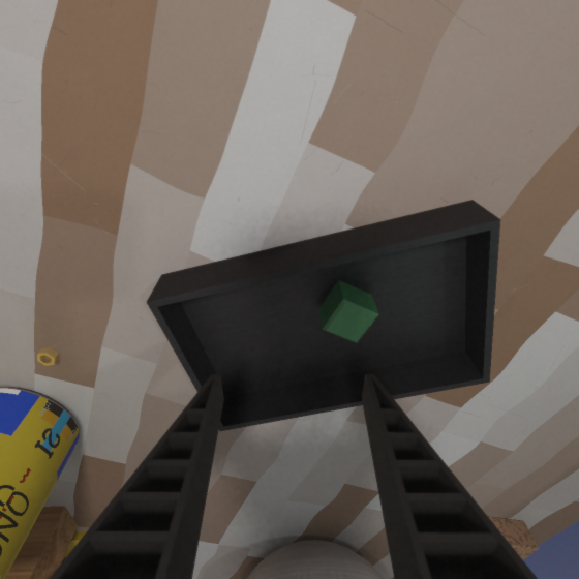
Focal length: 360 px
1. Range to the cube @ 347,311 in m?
Around 0.175 meters
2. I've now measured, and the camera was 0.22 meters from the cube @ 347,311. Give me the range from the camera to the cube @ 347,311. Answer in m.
0.22 meters
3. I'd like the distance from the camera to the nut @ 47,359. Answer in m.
Around 0.272 meters
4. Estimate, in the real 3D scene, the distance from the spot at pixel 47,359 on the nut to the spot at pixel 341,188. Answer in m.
Around 0.25 meters
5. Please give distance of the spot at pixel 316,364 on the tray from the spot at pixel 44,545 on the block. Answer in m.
Around 0.339 meters
